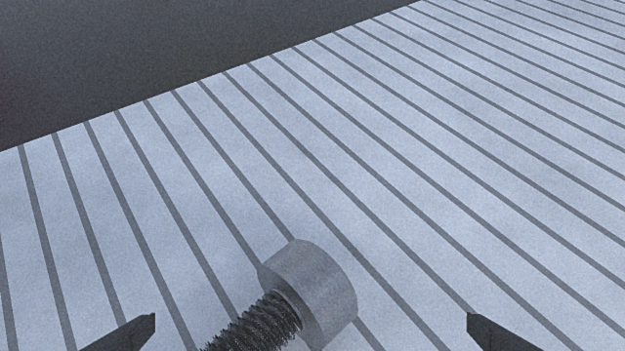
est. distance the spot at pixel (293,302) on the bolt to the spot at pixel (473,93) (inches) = 7.9
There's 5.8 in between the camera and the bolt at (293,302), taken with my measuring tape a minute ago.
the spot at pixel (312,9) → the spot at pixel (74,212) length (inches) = 81.5
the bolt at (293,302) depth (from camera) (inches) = 5.8
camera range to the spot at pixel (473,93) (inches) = 10.9
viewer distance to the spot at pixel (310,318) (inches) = 5.7
